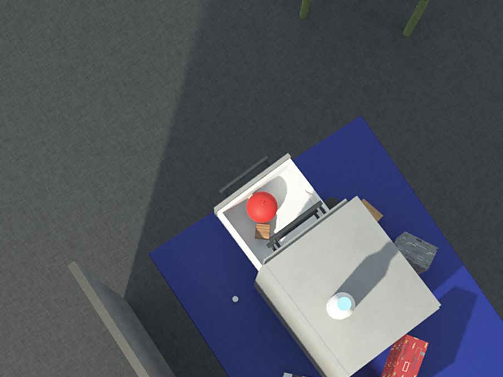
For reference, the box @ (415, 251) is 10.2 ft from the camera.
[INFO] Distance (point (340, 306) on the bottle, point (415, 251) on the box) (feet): 1.9
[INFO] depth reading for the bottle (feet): 8.5
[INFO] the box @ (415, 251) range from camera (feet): 10.2
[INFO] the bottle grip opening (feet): 0.2
